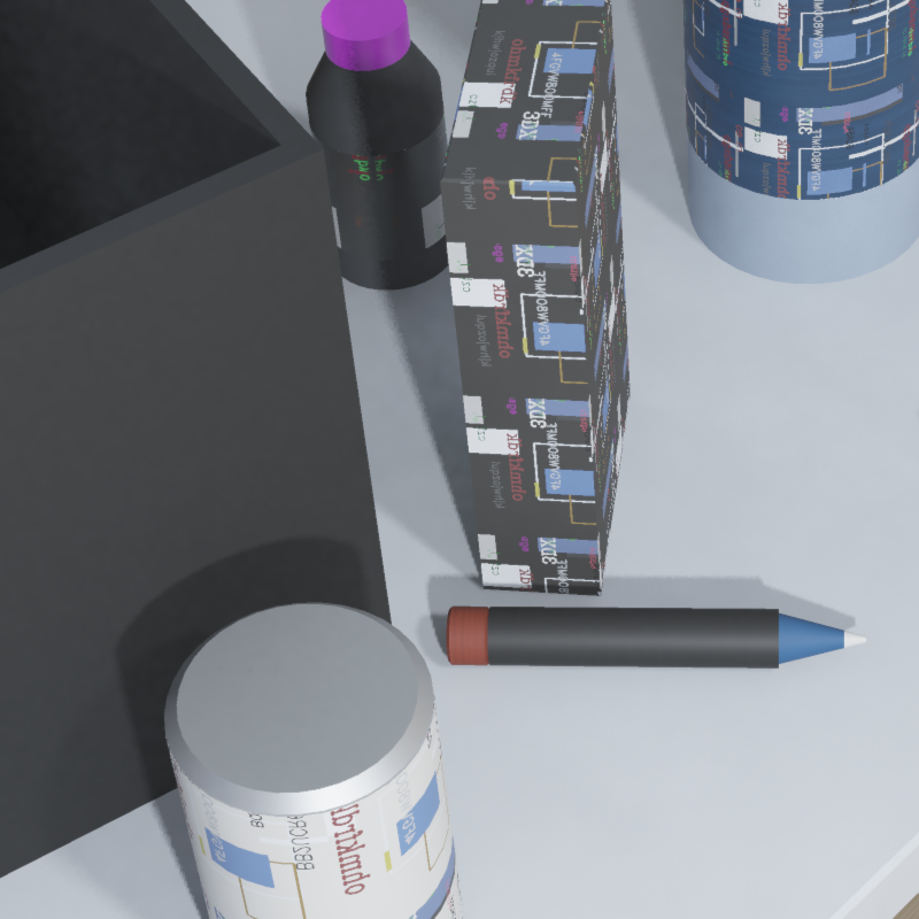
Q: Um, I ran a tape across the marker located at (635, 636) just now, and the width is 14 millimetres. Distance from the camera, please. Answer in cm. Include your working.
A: Physical size = 1.4 cm (as stated)
Edge pixels: (656, 607), (656, 666)
Apparent size = 666 − 607 = 59 px
Focal length ≈ 2880 px
Depth = focal length × physical size ÷ apparent size = 2880 × 1.4 ÷ 59 = 68.3 cm
